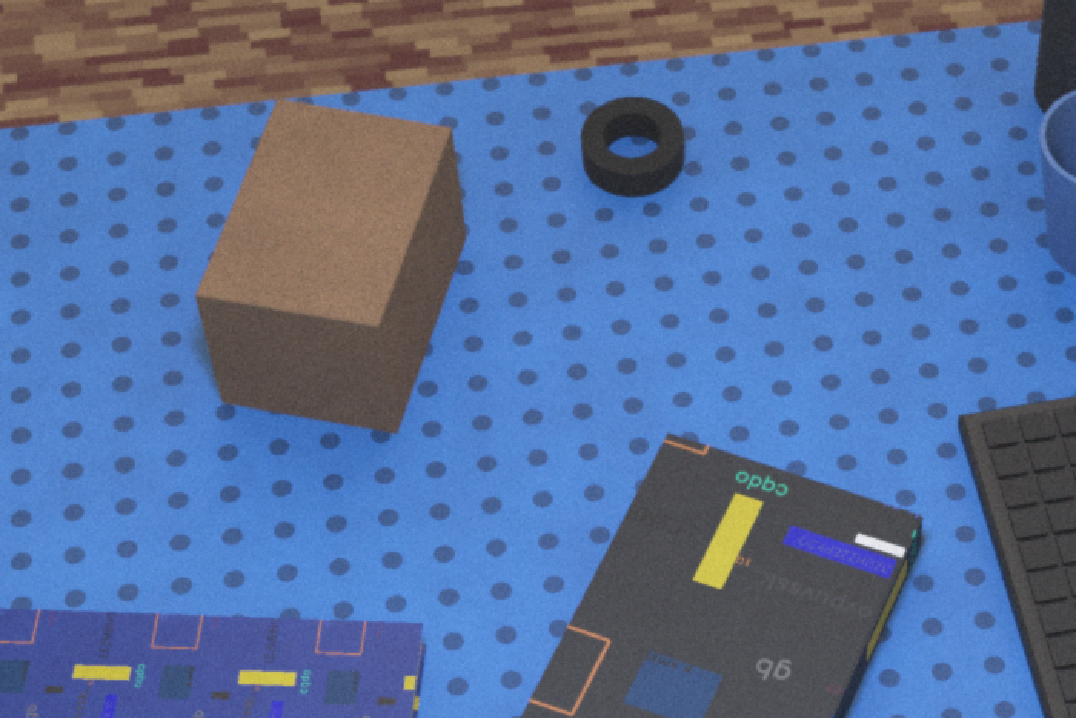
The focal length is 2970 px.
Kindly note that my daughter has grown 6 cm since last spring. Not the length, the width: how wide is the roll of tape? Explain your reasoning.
Depth ≈ 160.5 cm
Edge pixels: (581, 146), (683, 146)
Size in the image = 683 − 581 = 102 px
Physical size = depth × size in the image / focal length = 160.5 × 102 / 2970 = 5.5 cm
